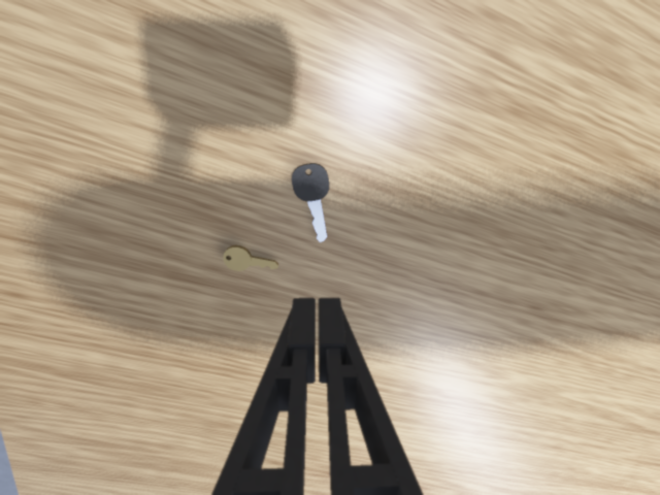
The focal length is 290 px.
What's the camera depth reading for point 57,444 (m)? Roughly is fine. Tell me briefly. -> Its depth is about 0.31 m.
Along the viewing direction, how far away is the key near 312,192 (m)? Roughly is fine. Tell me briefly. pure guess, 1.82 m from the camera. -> Its depth is about 0.19 m.
